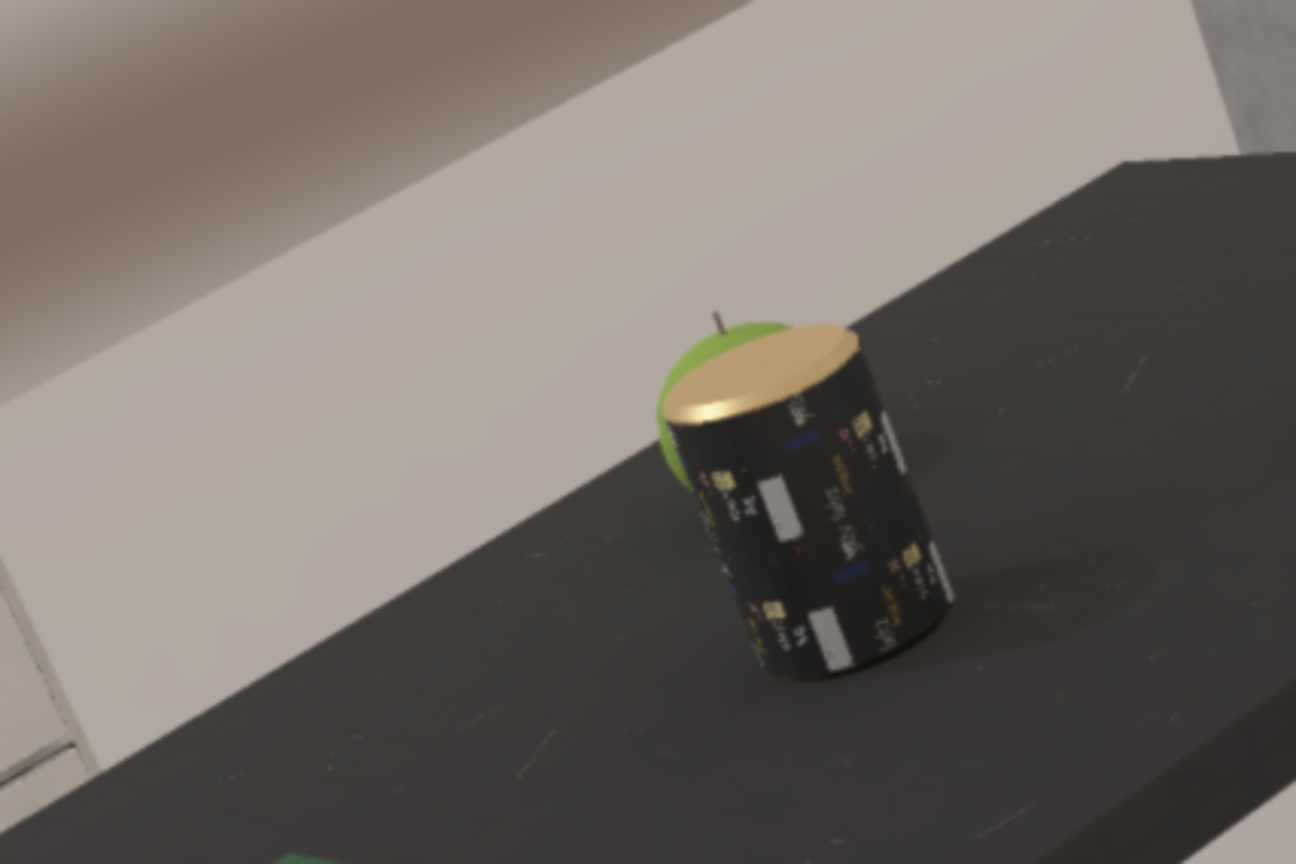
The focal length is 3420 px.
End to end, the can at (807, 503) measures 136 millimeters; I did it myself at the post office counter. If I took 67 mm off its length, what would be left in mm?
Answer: 69
